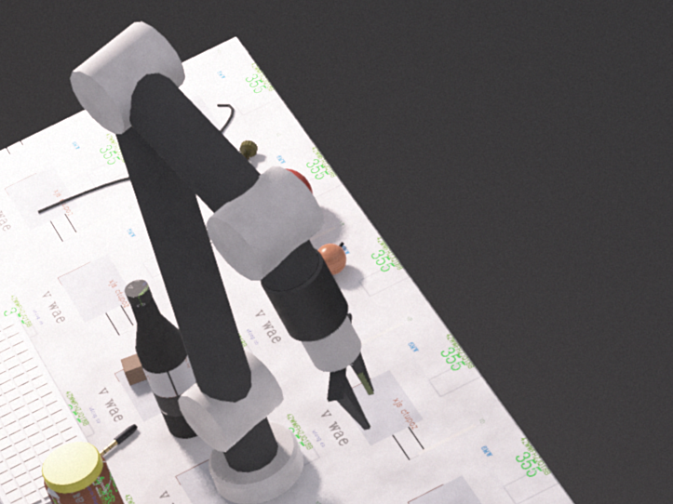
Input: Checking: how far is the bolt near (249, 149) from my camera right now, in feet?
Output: 16.4 feet
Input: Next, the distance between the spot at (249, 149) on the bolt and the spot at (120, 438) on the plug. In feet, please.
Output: 1.7 feet
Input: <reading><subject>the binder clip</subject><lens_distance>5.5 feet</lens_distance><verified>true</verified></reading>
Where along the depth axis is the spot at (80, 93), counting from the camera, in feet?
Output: 13.5 feet
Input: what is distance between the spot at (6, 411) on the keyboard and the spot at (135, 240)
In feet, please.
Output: 1.1 feet
